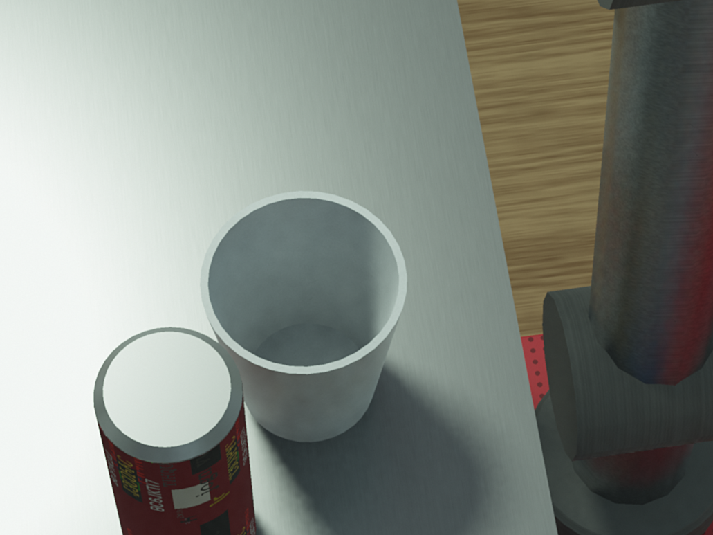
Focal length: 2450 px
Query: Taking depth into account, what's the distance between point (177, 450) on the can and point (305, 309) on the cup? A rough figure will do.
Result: 17 cm
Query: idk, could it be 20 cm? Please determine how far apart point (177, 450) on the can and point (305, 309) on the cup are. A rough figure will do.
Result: 17 cm
